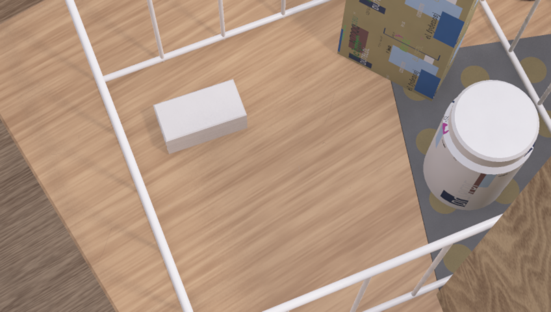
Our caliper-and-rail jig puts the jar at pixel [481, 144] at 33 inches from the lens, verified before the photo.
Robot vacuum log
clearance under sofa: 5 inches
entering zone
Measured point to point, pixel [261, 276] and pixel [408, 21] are 11 inches apart.
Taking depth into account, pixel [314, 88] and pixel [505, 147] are 10 inches apart.
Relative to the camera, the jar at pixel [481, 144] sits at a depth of 33 inches.
